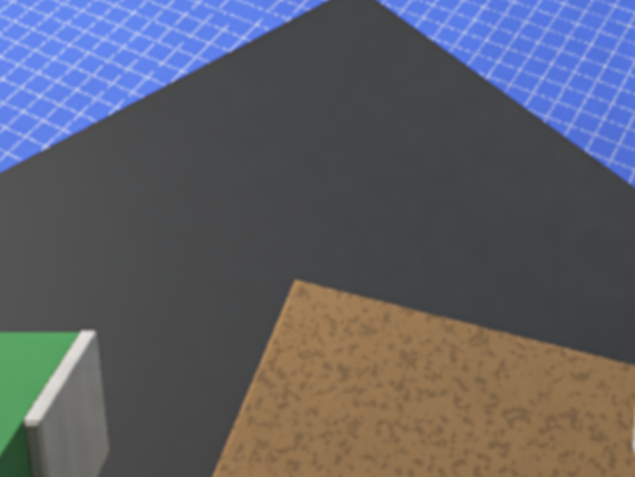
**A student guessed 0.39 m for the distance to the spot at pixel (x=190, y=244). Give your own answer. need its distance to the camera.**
0.302 m

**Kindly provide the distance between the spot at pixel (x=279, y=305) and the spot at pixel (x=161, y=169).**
0.068 m

